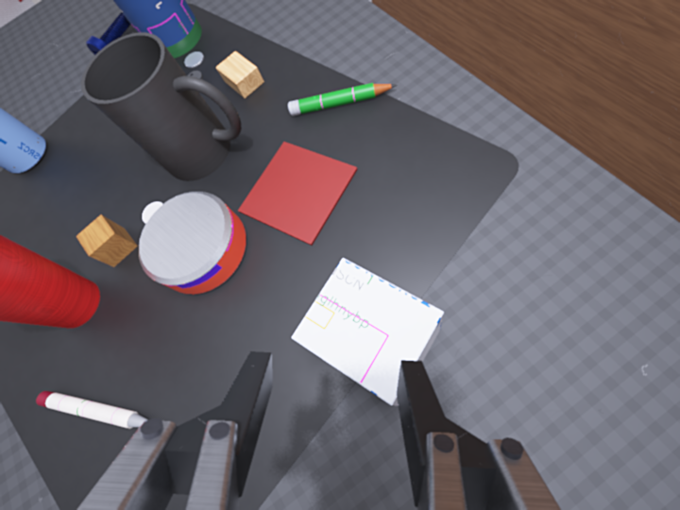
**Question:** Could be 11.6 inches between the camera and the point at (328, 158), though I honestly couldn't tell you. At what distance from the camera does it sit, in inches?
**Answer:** Approx. 13.4 inches

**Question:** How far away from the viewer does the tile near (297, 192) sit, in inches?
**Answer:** Approx. 13.2 inches

